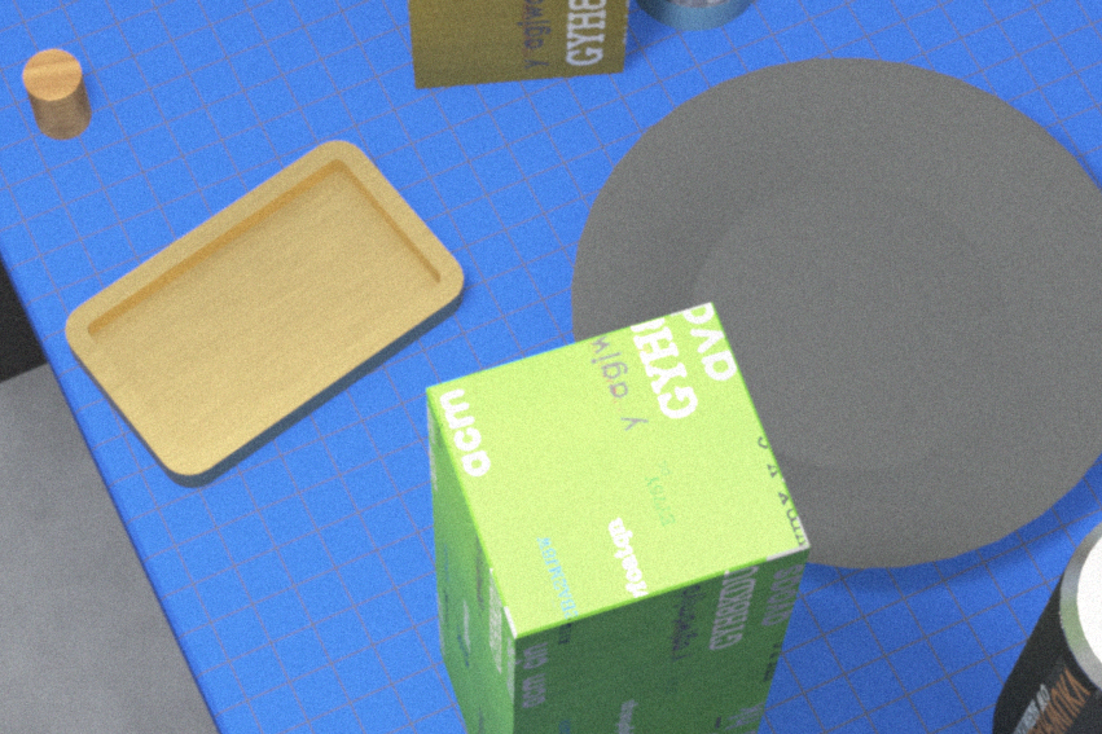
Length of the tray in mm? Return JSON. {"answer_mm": 121}
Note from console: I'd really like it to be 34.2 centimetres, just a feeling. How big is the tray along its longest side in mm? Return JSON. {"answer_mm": 121}
